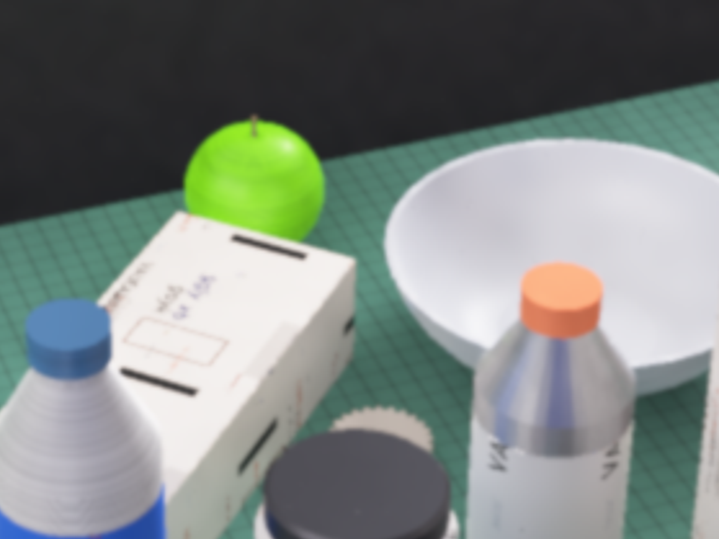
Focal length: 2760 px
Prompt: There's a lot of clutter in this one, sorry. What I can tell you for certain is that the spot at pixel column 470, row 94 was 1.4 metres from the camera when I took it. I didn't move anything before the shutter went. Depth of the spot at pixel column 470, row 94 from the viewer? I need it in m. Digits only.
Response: 1.4

